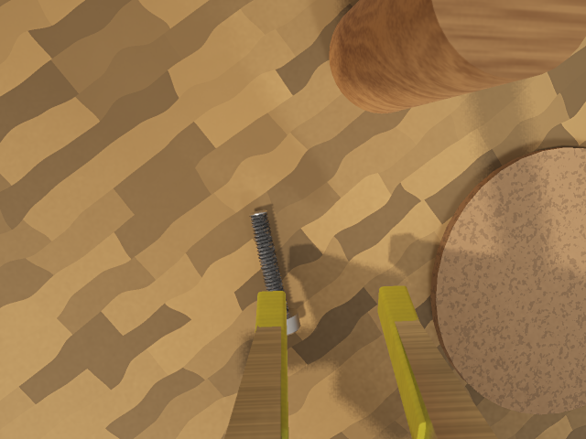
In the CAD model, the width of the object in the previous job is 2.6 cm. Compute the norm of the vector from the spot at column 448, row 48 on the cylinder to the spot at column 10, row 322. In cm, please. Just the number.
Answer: 14.2
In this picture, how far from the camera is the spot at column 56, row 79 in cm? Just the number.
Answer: 13.9
